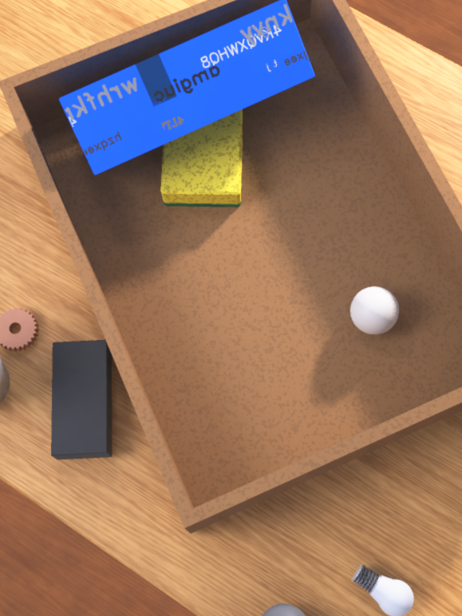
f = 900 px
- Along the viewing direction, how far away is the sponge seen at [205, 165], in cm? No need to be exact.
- 78 cm
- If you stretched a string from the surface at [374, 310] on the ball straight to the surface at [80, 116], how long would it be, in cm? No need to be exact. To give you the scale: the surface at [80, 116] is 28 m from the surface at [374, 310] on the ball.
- That 28 m doesn't fit this picture. I'd estimate 28 cm.
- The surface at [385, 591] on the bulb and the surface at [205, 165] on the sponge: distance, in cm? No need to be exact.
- 38 cm
